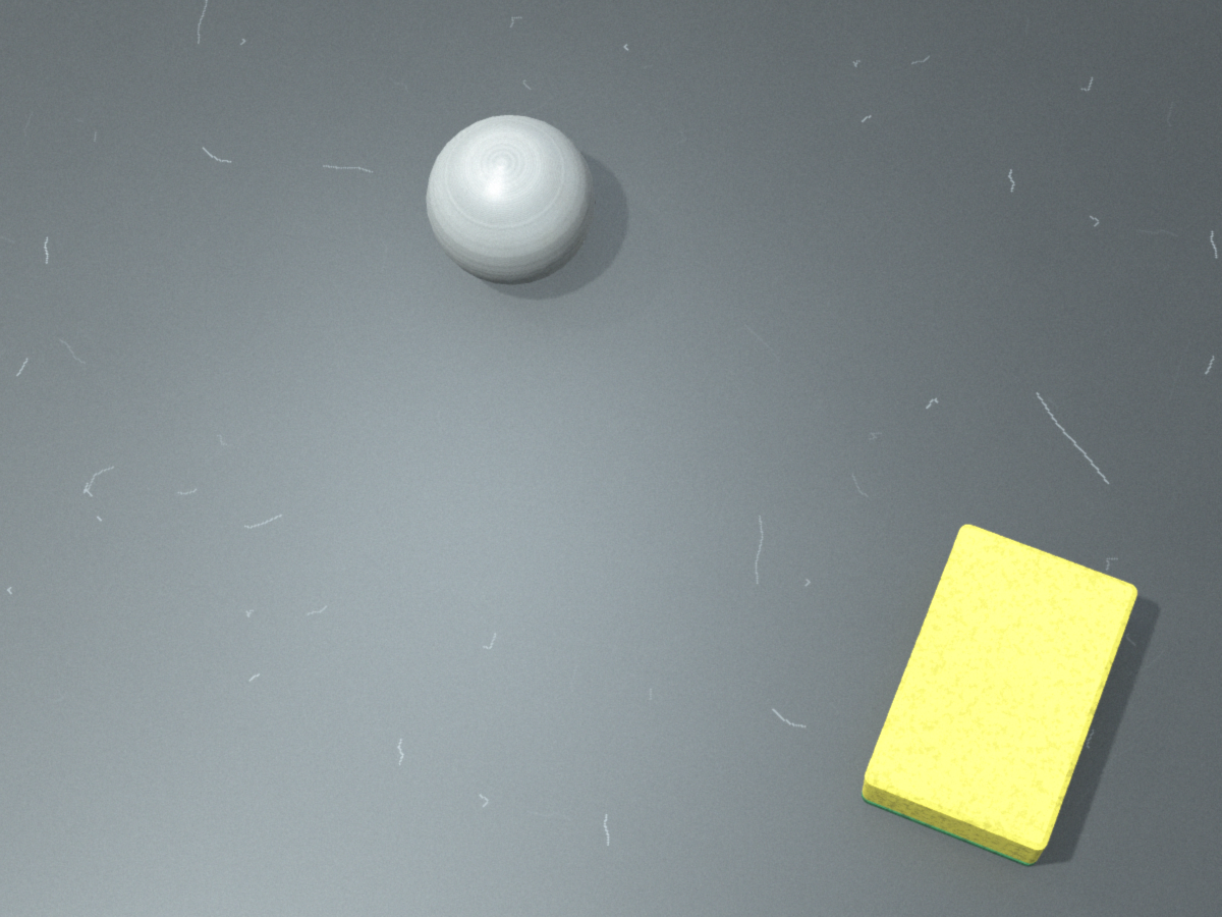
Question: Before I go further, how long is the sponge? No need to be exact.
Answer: 11 cm.

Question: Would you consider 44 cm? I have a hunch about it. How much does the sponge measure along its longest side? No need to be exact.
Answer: 11 cm.

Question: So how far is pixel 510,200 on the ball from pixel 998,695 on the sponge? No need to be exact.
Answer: 26 cm.

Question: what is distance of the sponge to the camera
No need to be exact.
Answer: 85 cm.

